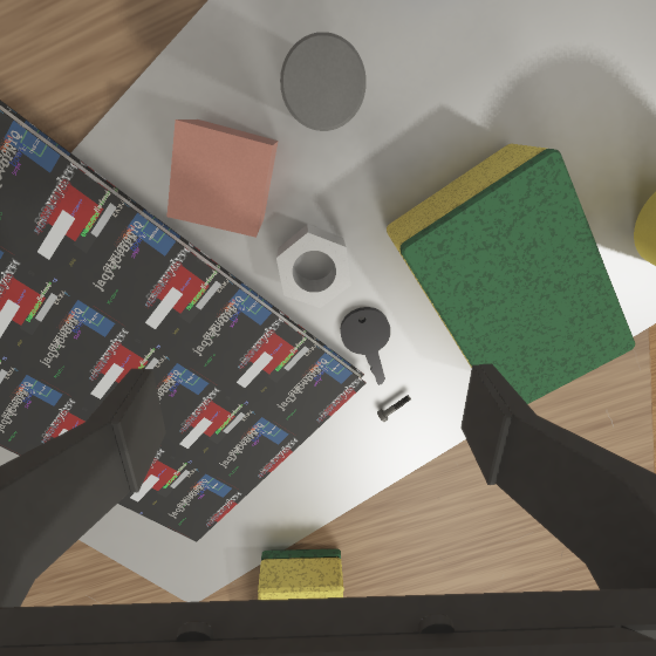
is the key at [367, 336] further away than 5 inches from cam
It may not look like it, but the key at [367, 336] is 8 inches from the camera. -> yes
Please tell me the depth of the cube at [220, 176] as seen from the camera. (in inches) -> roughly 6 inches
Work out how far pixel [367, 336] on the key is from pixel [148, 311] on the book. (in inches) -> roughly 4 inches
